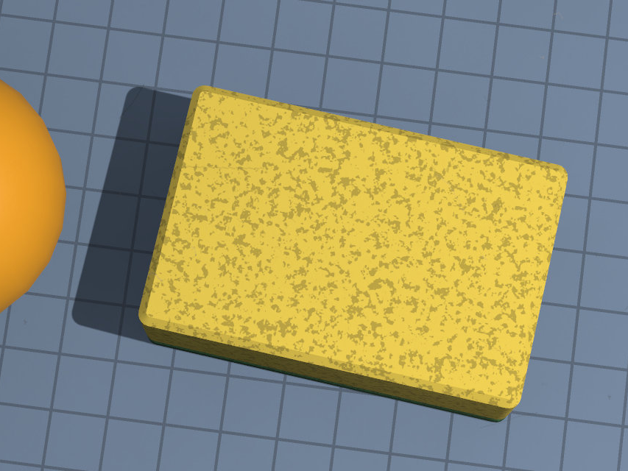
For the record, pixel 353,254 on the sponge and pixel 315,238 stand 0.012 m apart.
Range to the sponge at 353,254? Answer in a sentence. It's 0.647 m away.
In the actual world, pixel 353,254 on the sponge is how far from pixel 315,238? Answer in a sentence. That's given as 0.012 m.
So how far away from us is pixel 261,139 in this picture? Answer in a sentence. The camera is 0.653 m from pixel 261,139.
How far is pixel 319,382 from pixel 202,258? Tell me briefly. Straight line: 0.064 m.
